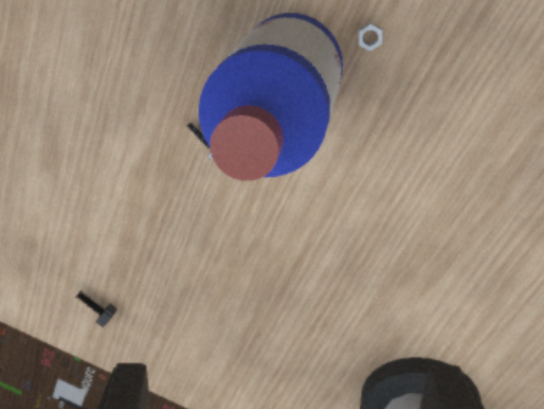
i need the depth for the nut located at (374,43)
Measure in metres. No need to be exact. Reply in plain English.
Roughly 0.35 metres from the viewpoint.
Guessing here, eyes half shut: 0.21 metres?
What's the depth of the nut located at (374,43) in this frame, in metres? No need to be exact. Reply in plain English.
About 0.35 metres.
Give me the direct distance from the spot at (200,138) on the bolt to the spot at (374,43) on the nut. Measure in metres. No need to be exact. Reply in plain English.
My estimate is 0.12 metres.
